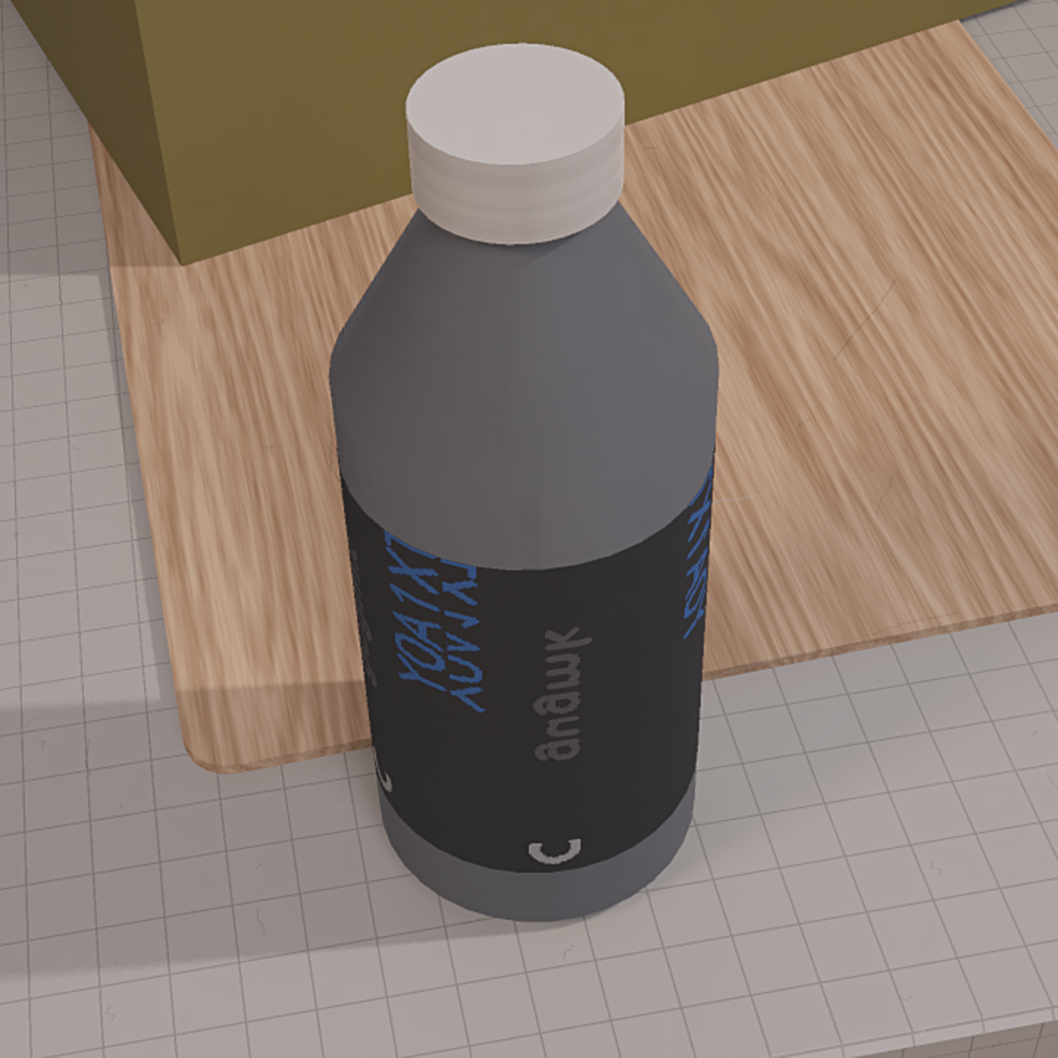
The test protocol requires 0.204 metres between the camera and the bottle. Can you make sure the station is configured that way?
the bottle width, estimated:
0.057 metres
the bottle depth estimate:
0.29 metres
